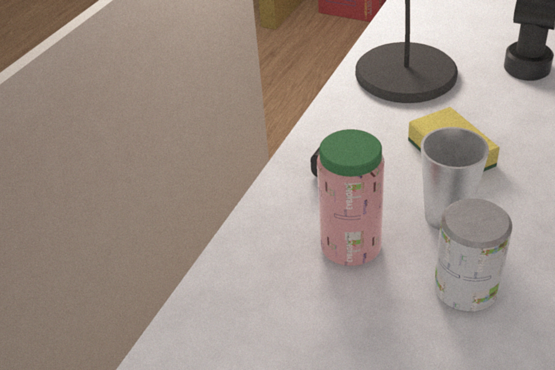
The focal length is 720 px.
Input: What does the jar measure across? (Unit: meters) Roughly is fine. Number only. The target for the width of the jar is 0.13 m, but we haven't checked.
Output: 0.07
